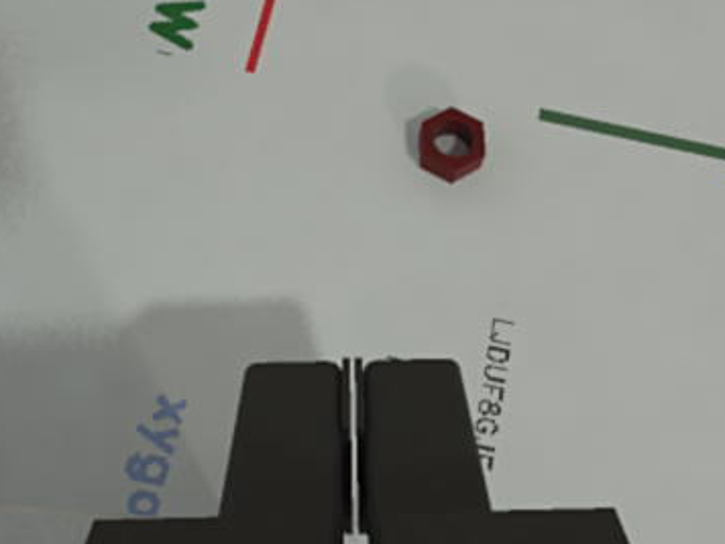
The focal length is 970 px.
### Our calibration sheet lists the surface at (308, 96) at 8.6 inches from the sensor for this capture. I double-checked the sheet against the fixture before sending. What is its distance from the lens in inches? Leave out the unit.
8.6

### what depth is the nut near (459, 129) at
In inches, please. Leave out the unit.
8.4

